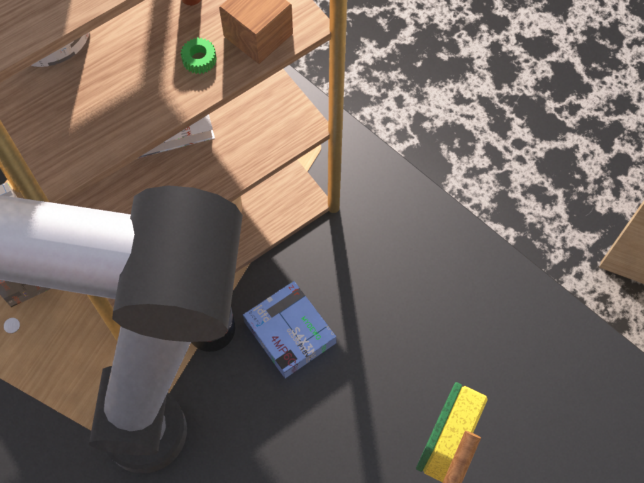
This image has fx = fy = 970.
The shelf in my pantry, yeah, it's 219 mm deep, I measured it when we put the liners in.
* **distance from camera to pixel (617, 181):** 2188 mm
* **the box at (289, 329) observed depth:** 1163 mm
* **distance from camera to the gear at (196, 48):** 884 mm
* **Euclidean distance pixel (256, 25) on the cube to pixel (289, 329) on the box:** 432 mm
